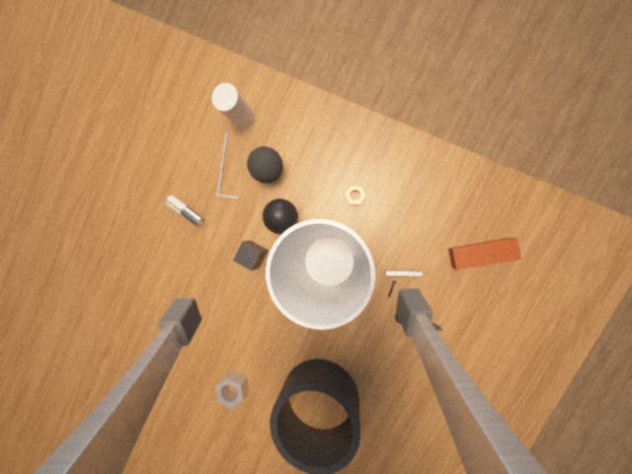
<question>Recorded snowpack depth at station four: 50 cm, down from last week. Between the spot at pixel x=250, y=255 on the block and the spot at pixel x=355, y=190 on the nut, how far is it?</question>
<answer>13.7 cm</answer>
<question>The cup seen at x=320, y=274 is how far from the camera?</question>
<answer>28.2 cm</answer>
